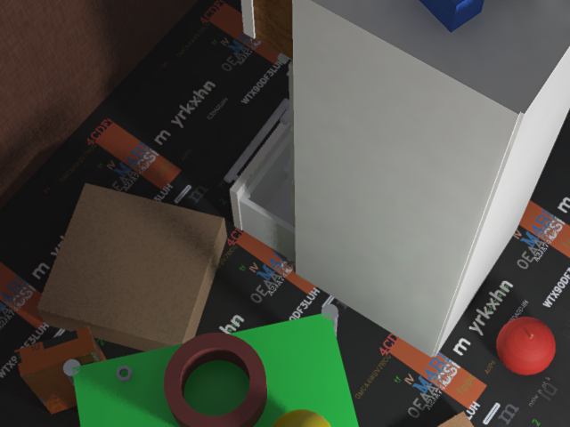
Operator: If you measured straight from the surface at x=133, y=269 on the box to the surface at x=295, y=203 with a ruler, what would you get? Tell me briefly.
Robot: I get 0.28 meters.
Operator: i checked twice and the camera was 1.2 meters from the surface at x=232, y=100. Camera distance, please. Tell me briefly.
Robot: I'll go with the given 1.2 meters.
